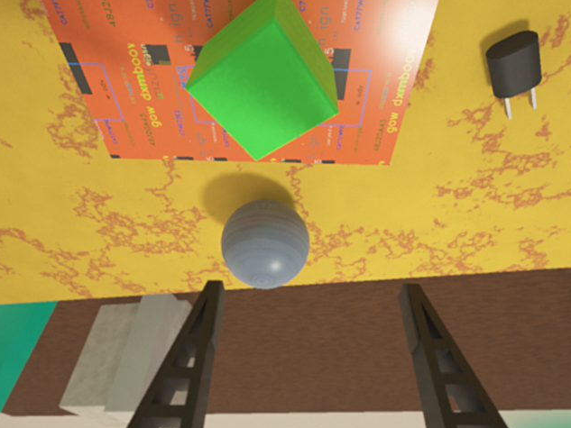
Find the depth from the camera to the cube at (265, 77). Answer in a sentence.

The cube at (265, 77) is at a depth of 5.3 in.

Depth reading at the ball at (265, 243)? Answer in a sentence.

The ball at (265, 243) sits 9 in from the camera.

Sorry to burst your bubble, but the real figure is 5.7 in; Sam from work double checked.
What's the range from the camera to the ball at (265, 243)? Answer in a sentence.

The ball at (265, 243) is at a depth of 5.7 in.

